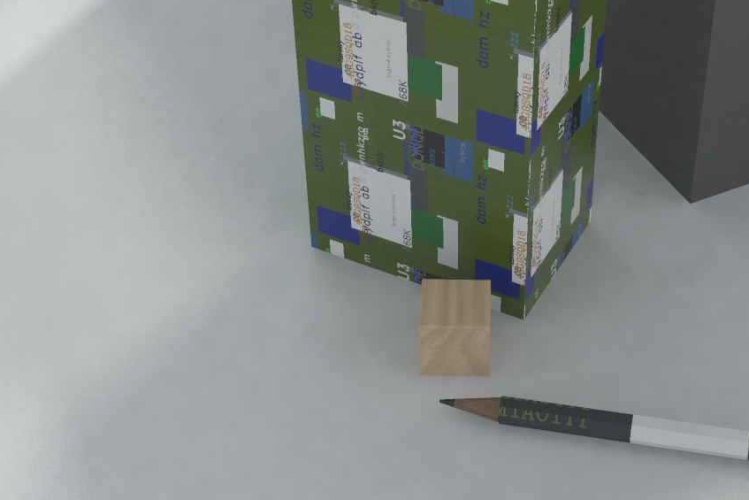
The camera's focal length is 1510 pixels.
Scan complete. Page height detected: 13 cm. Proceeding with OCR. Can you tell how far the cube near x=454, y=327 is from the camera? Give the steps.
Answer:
True span ≈ 2.5 cm
Opposite edges: (419, 327), (490, 327)
Apparent span = 490 - 419 = 71 px
Distance = focal length × true span / apparent span = 1510 × 2.5 / 71 = 53.2 cm
